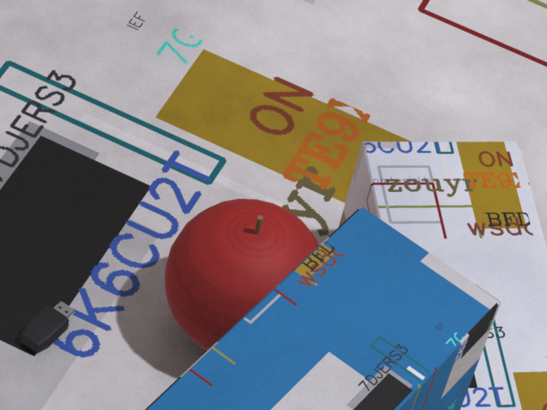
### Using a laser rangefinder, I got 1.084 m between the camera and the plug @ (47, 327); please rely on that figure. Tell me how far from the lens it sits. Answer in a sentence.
That's given as 1.084 m.

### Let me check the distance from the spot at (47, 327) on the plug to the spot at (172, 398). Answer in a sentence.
It comes to 0.295 m.

